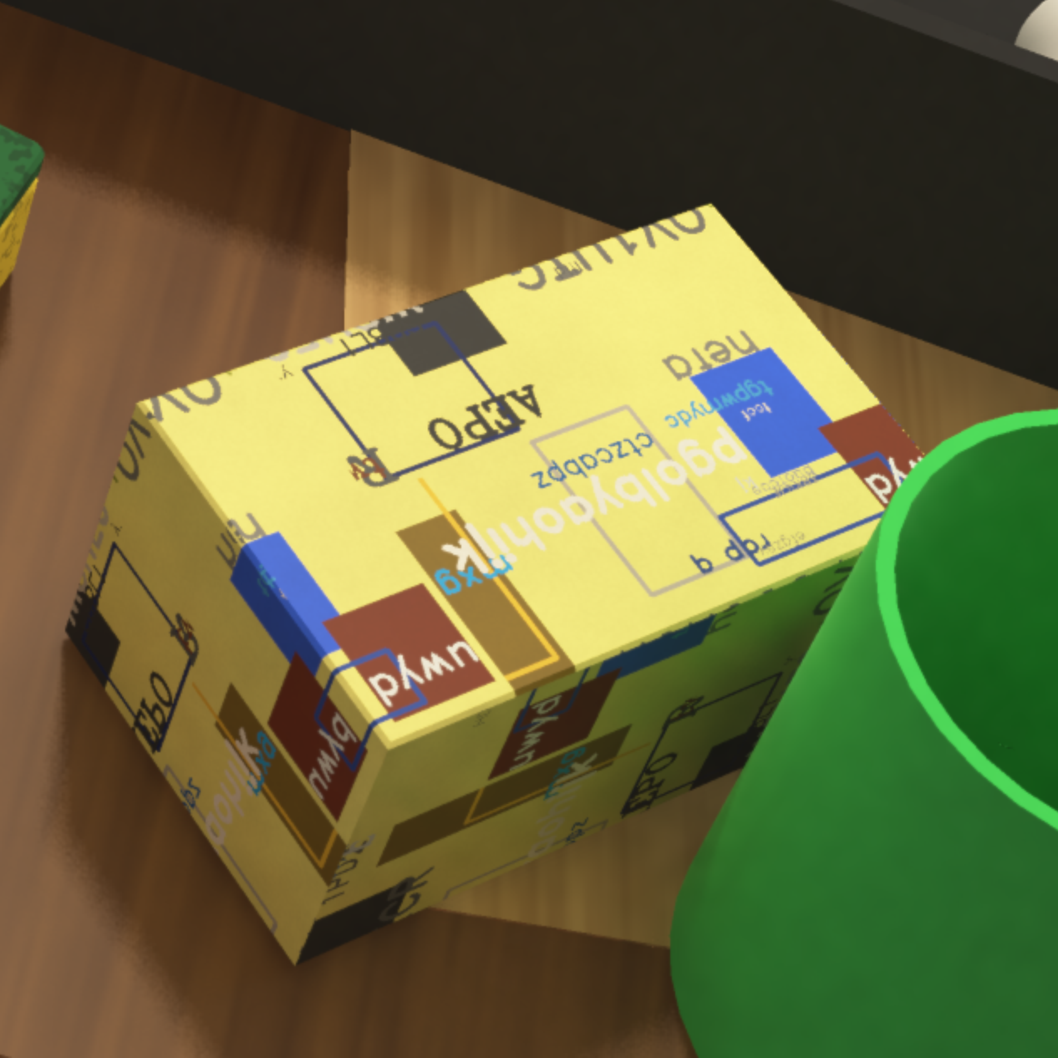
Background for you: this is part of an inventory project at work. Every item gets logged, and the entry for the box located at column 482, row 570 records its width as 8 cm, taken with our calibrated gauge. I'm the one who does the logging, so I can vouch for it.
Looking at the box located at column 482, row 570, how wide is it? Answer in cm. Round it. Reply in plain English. According to the information above, 8 cm.
